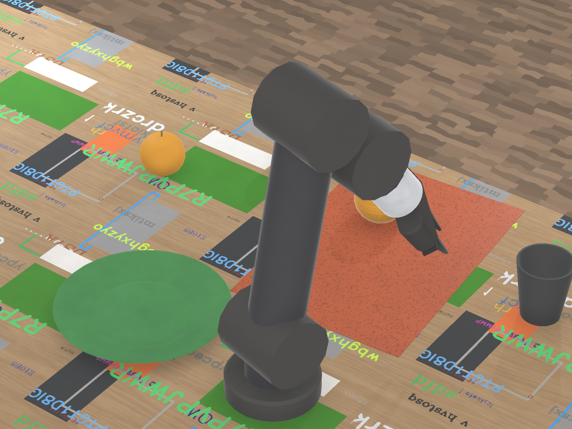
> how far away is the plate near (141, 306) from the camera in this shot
2.58 meters.
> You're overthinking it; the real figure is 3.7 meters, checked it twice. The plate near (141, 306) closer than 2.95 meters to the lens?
No.
